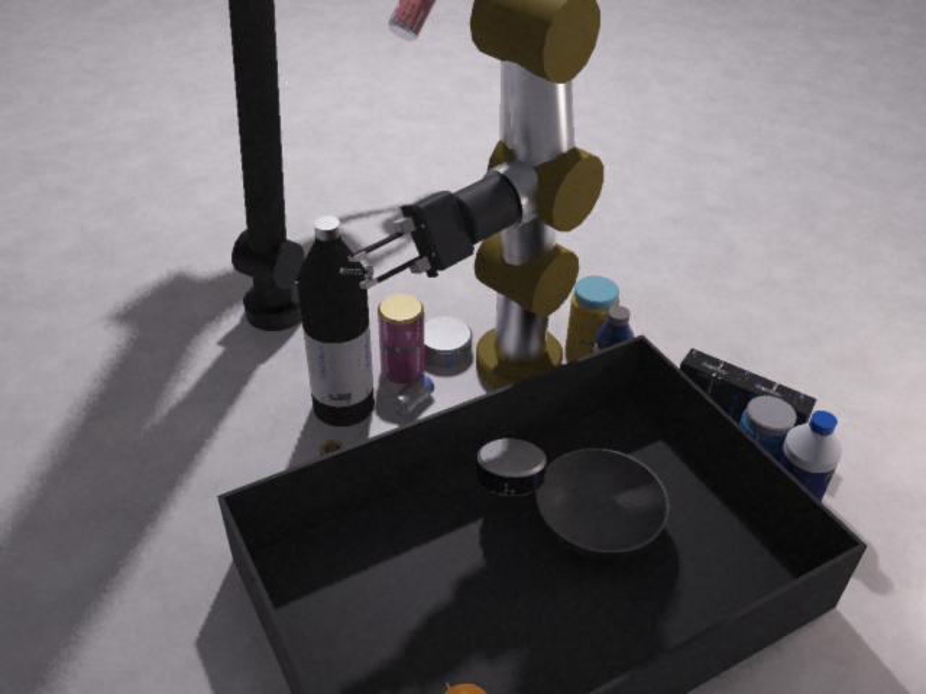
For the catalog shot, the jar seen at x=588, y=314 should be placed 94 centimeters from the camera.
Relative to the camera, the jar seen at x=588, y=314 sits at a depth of 130 centimeters.
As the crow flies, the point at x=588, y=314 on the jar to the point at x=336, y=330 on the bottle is 37 centimeters.
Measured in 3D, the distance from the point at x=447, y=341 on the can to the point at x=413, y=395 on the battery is 12 centimeters.
